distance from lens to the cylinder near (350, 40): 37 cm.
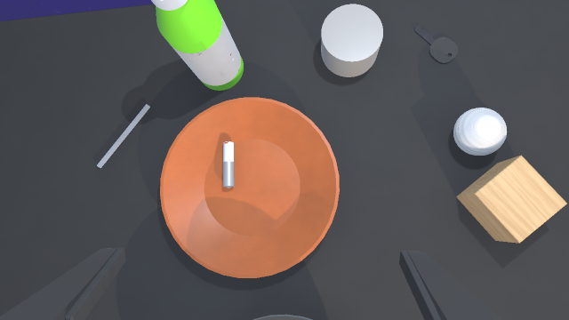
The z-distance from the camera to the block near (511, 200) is 32.9 cm.
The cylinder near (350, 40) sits 37 cm from the camera.
